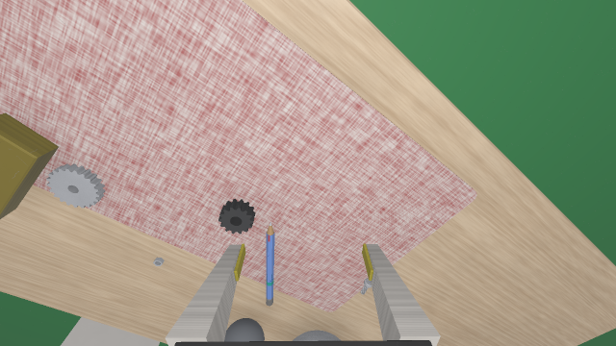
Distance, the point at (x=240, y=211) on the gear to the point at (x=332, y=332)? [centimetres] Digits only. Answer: 27.7
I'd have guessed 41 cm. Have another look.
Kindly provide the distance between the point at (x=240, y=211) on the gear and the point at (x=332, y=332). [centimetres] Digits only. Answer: 27.7
